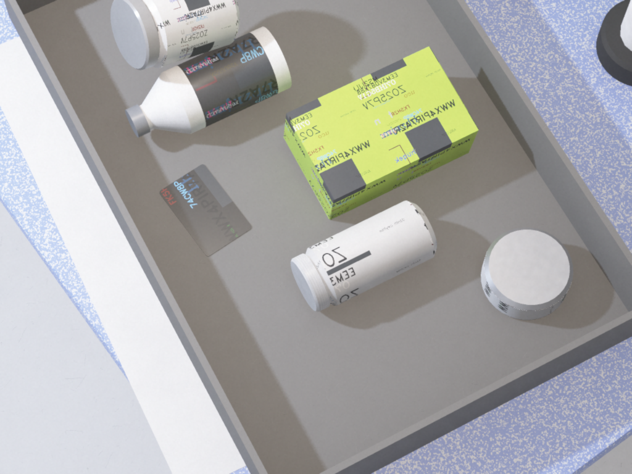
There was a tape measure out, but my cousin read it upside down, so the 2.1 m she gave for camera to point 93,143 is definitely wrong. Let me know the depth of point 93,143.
1.55 m
